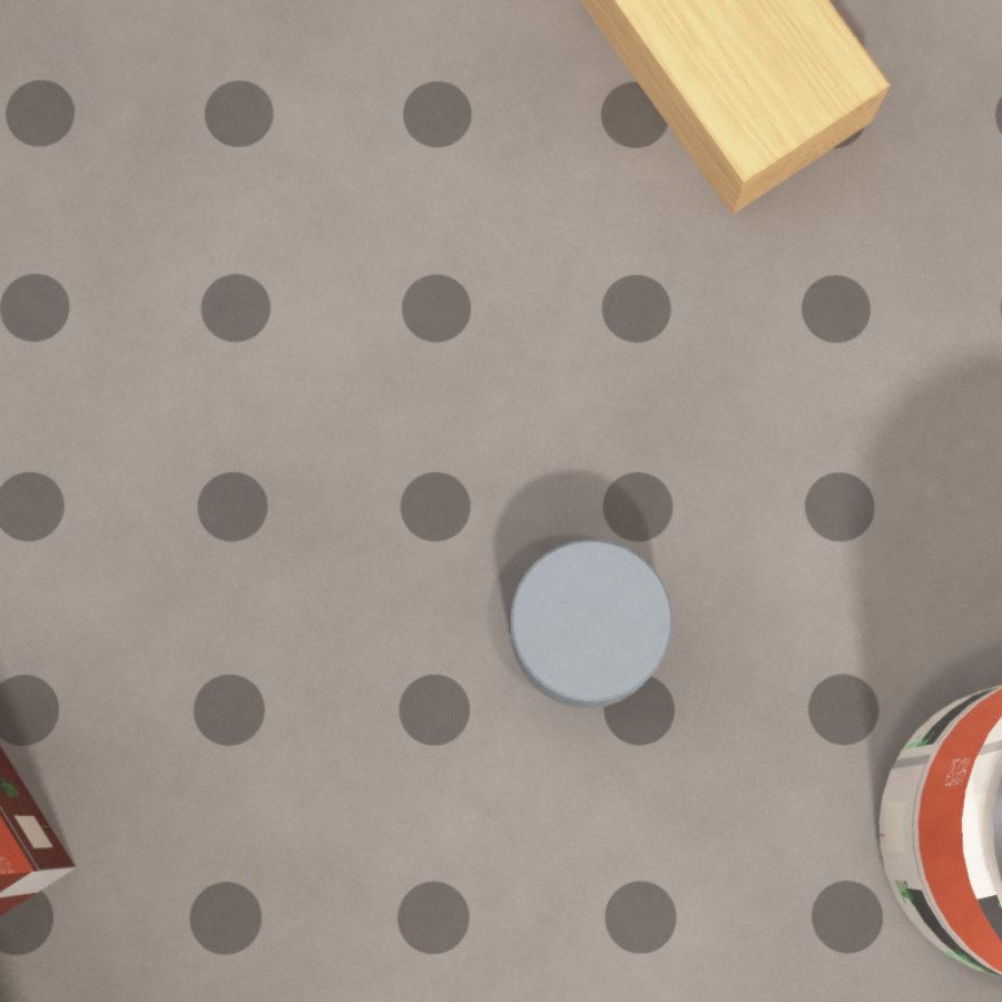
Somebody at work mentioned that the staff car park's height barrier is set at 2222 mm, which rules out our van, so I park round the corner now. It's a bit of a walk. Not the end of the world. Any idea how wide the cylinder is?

approximately 41 mm

